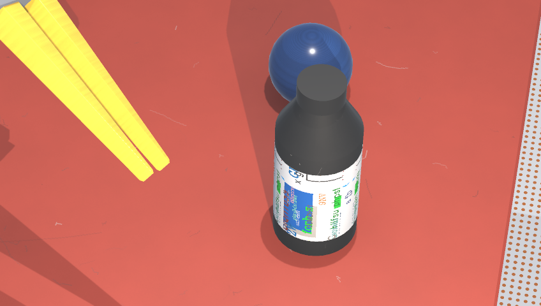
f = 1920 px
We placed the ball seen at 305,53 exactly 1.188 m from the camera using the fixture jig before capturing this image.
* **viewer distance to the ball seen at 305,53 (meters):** 1.188
